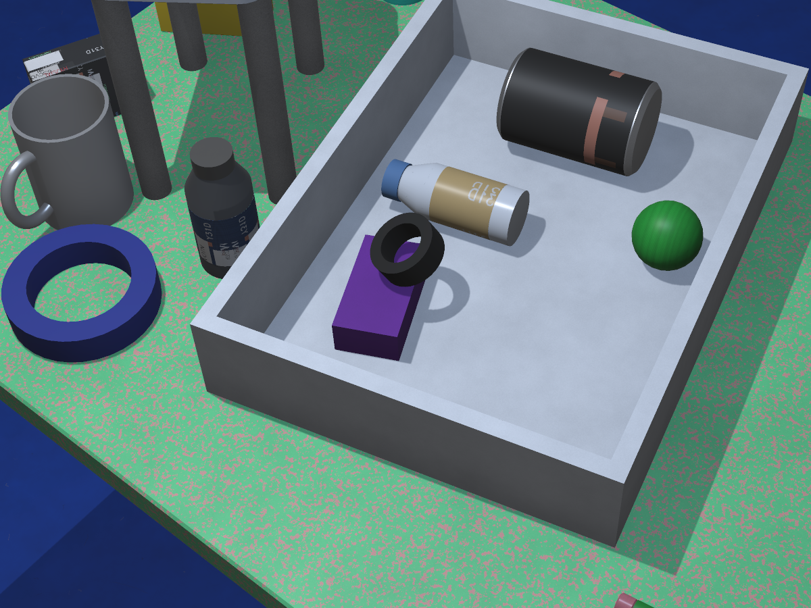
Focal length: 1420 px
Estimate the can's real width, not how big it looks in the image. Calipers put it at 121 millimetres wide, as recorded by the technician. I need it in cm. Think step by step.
Actual span ≈ 12.1 cm (given)
So the width is 12.1 cm.
